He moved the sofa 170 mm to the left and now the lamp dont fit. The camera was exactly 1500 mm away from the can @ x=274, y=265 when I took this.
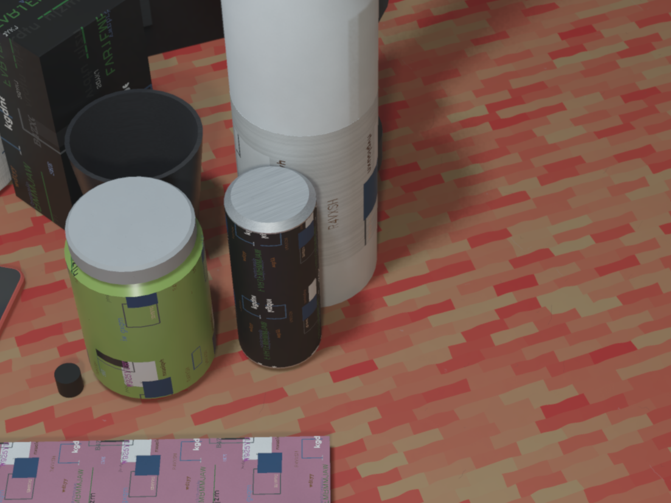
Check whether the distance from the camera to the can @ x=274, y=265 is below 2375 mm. Yep
